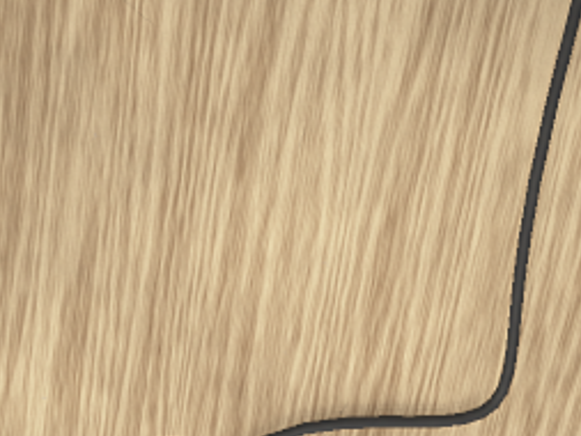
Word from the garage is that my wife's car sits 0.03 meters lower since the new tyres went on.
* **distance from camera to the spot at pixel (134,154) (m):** 0.239
